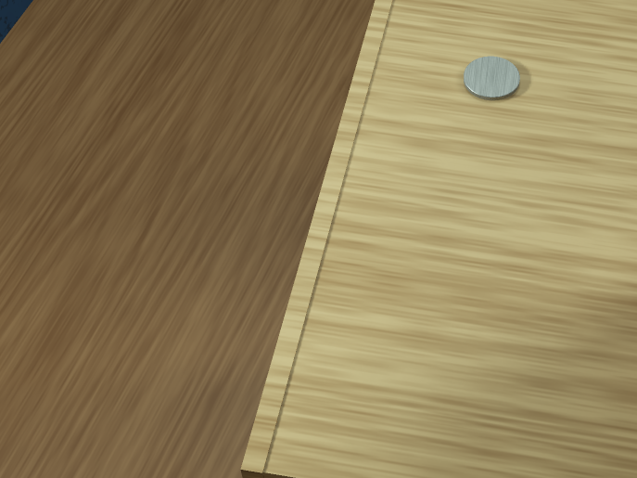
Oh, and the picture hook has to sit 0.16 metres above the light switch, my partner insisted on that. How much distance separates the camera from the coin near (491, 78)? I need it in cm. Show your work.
True size ≈ 2.1 cm
Opposite edges: (464, 78), (519, 78)
Apparent size = 519 - 464 = 55 px
Focal length ≈ 1290 px
Depth = focal length · true size / apparent size = 1290 · 2.1 / 55 = 49.3 cm
